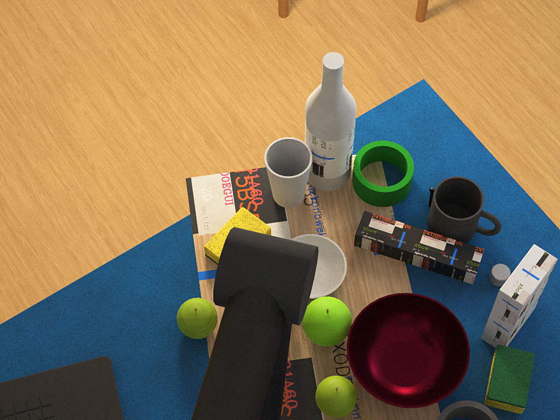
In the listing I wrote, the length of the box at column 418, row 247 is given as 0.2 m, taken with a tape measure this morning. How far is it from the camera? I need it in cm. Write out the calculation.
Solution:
Real size = 20.0 cm (as stated)
Endpoints: (358, 227), (478, 266)
Size in the image = √((478 - 358)² + (266 - 227)²) = 126 px
Focal length ≈ 1110 px
Distance = focal length · real size / size in the image = 1110 · 20.0 / 126 = 176.2 cm
